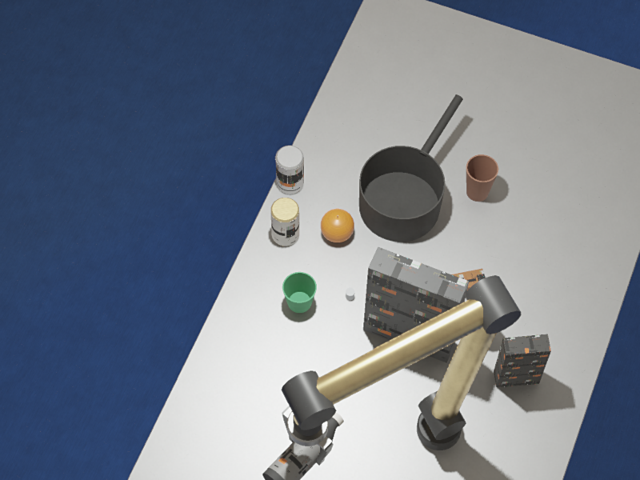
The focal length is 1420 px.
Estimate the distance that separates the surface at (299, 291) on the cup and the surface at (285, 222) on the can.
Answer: 0.17 m
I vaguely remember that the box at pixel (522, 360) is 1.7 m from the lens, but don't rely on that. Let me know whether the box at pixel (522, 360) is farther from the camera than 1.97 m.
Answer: Yes
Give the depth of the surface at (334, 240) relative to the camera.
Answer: 3.31 m
